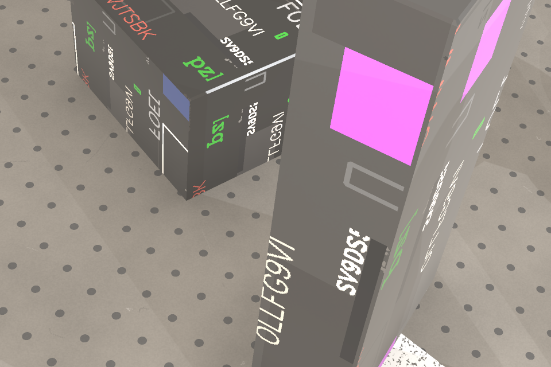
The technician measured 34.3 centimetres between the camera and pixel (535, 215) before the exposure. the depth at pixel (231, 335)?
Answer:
29.8 centimetres
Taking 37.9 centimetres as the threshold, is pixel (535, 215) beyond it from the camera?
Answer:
no
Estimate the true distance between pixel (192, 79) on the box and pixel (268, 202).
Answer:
5.7 centimetres
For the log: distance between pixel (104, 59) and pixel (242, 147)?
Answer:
5.9 centimetres
